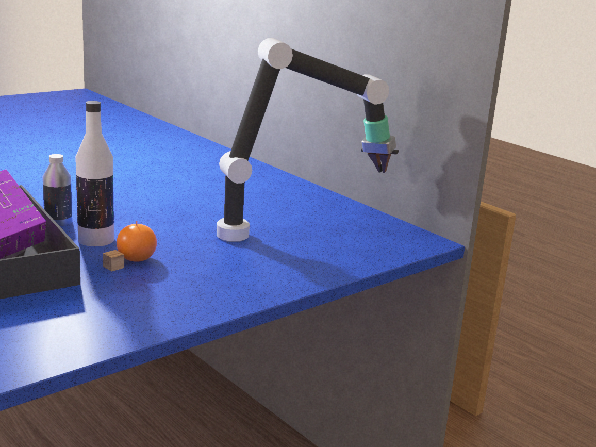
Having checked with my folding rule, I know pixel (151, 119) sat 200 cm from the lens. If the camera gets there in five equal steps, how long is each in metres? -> 0.4 meters
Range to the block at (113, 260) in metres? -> About 1.16 meters
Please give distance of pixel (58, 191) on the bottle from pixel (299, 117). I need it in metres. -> About 0.52 meters
